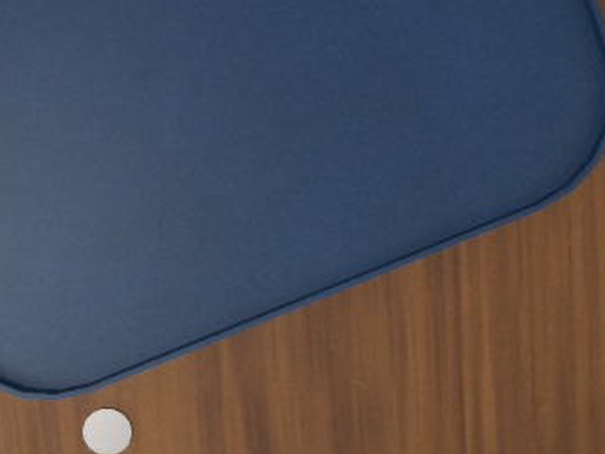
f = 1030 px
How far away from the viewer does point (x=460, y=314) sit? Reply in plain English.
38 centimeters, roughly.
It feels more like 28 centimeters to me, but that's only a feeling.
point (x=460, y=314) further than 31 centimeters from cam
Yes.
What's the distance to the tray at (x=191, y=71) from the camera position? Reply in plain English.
Somewhere near 36 centimeters.
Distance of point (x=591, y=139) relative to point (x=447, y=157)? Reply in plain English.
I get 5 centimeters.
